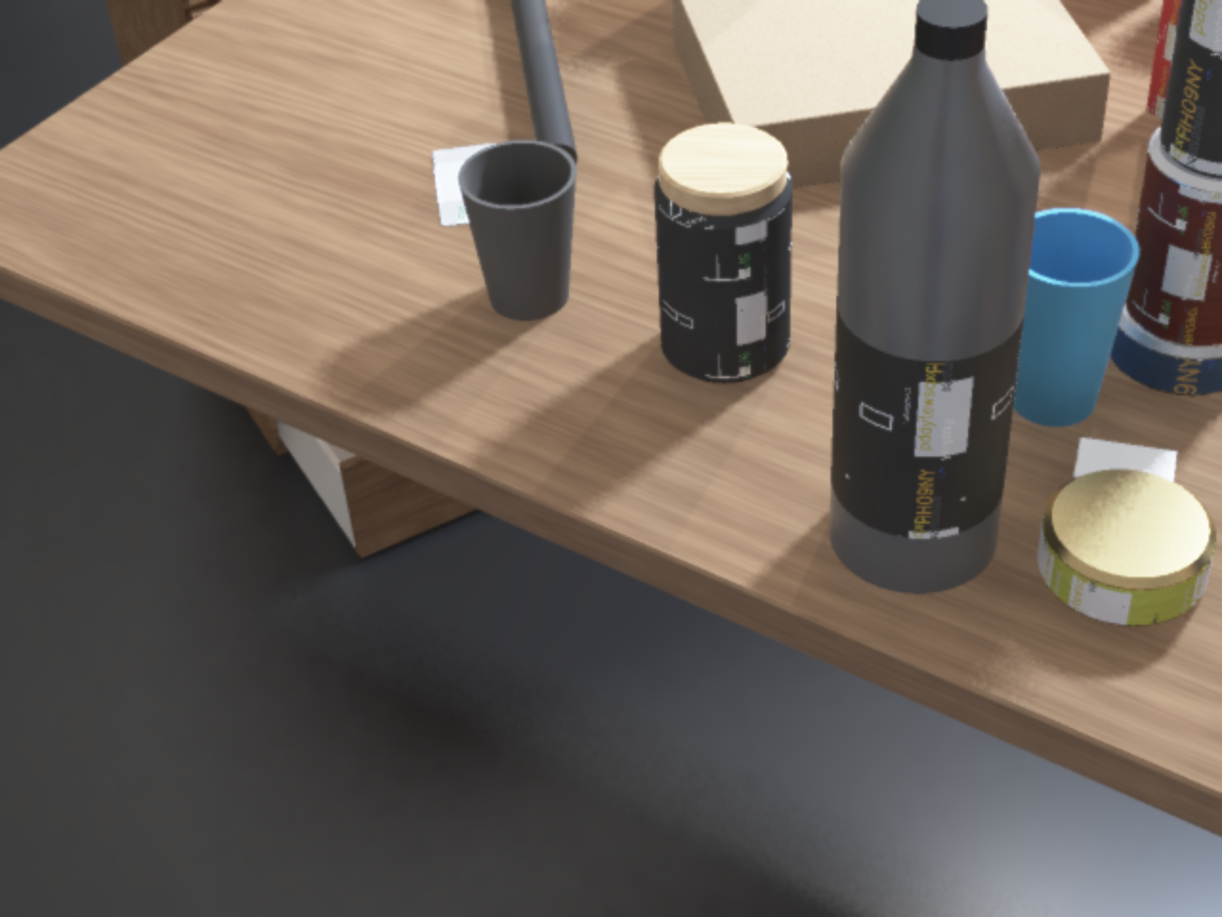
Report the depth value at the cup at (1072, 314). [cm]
about 102.6 cm

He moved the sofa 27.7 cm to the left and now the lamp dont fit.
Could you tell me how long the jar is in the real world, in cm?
about 14.5 cm

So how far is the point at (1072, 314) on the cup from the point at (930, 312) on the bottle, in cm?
about 17.6 cm

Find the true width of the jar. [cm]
about 7.4 cm

